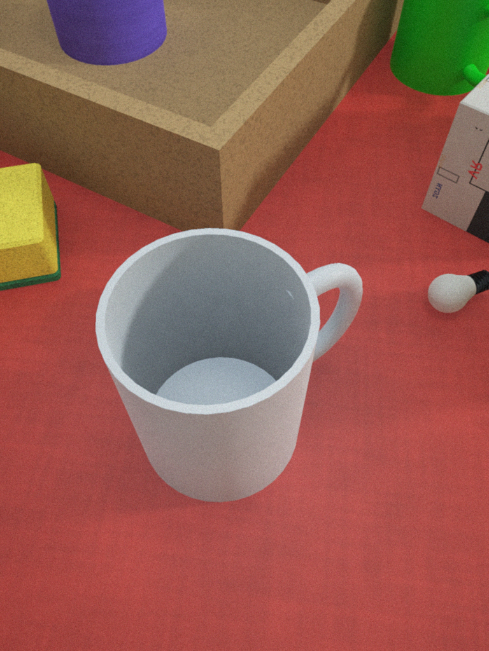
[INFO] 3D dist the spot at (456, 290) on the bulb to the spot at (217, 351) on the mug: 13.2 cm
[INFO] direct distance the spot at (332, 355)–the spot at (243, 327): 6 cm
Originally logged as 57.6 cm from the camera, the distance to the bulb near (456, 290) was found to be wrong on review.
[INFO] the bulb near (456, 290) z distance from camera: 29.3 cm
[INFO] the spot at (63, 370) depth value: 29.1 cm
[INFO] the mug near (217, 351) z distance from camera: 28.5 cm
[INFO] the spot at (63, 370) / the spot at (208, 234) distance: 12.9 cm
